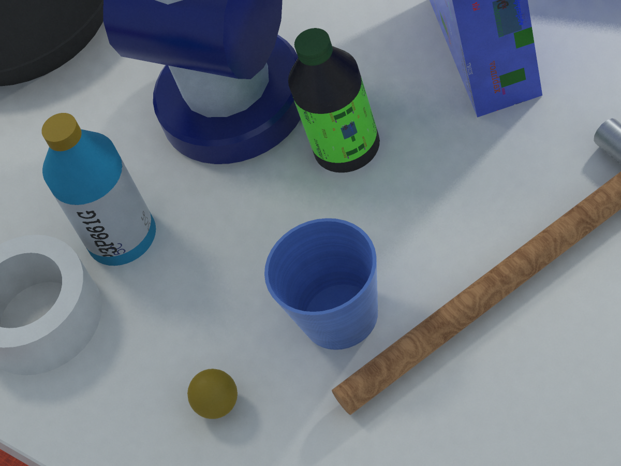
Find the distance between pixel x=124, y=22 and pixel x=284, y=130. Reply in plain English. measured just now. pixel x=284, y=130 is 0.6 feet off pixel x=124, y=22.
I get 0.6 feet.
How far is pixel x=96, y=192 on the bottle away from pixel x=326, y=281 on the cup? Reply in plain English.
Straight line: 0.7 feet.
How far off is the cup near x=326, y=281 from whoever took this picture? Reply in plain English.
It's 4.2 feet away.
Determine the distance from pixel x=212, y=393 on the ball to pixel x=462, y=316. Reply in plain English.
It comes to 0.7 feet.
